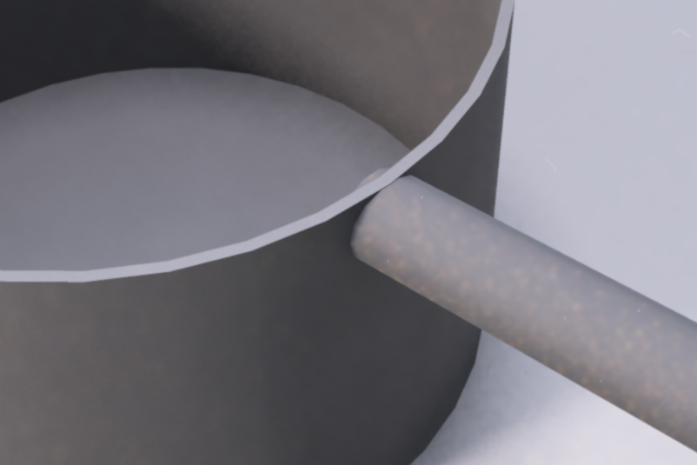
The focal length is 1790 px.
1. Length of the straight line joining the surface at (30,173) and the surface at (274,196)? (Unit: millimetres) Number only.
75
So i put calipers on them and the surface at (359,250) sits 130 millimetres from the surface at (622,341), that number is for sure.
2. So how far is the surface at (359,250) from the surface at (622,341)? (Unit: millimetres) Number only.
130
